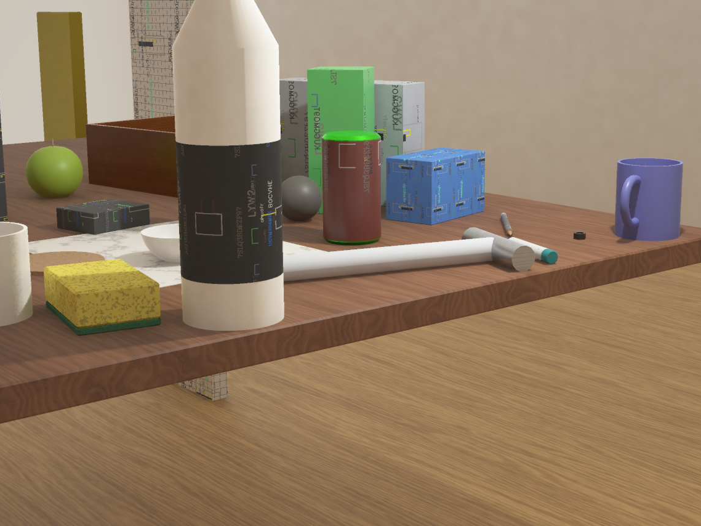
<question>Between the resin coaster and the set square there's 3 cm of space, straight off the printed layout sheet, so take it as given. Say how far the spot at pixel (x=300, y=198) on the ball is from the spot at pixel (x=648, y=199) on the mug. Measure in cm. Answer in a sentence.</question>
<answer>A straight line from the spot at pixel (x=300, y=198) on the ball to the spot at pixel (x=648, y=199) on the mug would be 41 cm long.</answer>
